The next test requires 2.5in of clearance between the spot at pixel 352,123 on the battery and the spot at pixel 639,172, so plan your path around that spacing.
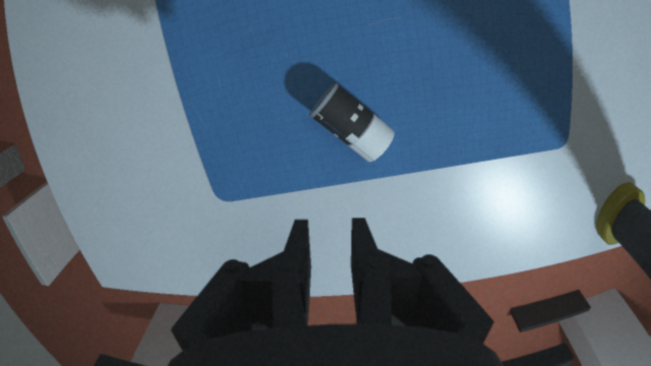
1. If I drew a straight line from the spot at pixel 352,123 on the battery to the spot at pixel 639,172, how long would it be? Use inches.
16.1
